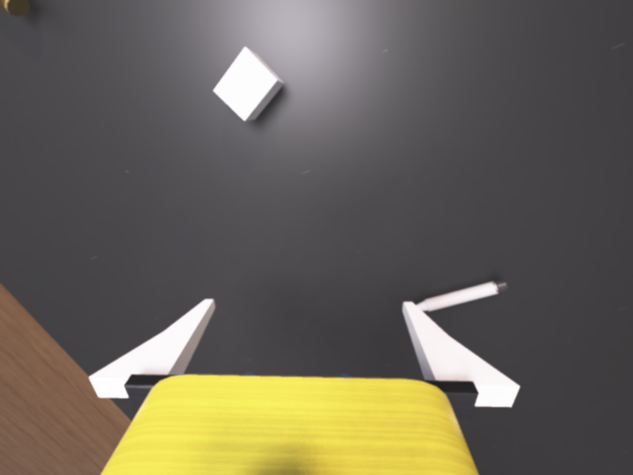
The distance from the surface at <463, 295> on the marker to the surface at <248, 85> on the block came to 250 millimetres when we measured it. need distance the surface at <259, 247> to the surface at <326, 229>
~65 millimetres
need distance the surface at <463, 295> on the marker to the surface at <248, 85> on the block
250 millimetres
